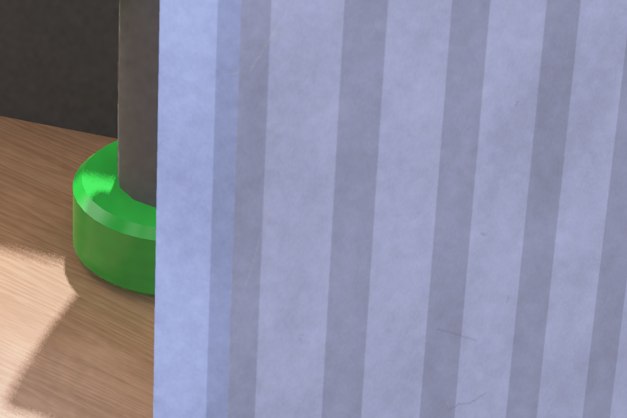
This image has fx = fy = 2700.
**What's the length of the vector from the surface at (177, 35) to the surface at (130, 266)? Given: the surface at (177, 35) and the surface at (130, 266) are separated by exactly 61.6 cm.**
61.6 cm

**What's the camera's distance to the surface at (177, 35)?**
53 cm from the camera.

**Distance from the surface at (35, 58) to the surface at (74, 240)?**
Straight line: 12.2 cm.

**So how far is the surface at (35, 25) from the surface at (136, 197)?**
It comes to 13.7 cm.

